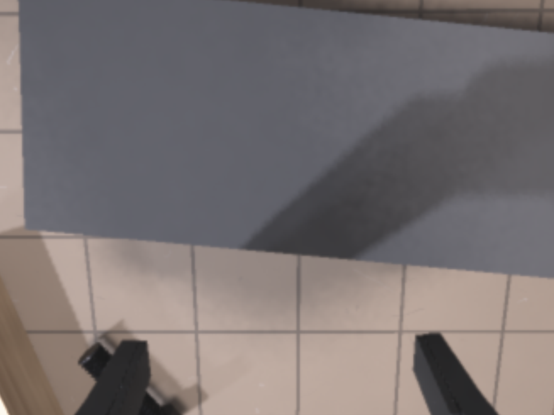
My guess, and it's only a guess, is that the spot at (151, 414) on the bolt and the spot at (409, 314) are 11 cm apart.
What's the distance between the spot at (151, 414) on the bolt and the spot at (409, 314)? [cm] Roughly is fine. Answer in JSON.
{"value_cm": 10}
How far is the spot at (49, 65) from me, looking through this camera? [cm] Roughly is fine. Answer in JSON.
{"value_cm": 9}
